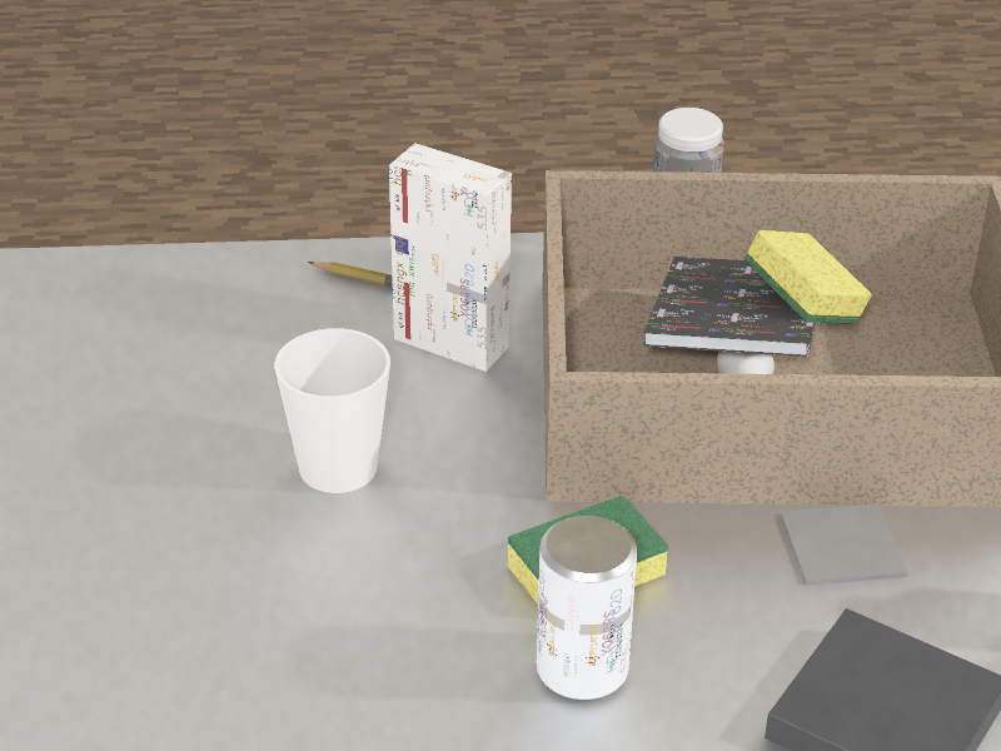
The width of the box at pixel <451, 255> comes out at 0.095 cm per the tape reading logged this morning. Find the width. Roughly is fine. I think there's been a mix-up: it looks like 10 cm, not 0.095 cm.
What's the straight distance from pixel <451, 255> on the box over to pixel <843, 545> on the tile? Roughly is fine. Approximately 40 cm.
